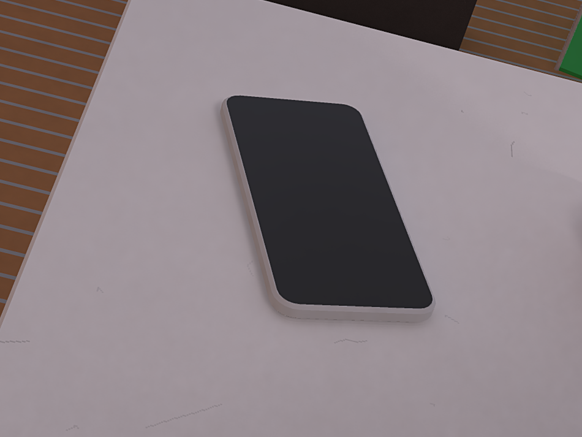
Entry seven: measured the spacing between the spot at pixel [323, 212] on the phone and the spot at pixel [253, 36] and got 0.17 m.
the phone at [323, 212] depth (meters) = 0.664
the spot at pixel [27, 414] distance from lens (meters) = 0.533
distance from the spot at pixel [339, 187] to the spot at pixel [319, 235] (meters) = 0.042
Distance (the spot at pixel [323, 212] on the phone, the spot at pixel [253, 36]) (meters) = 0.17
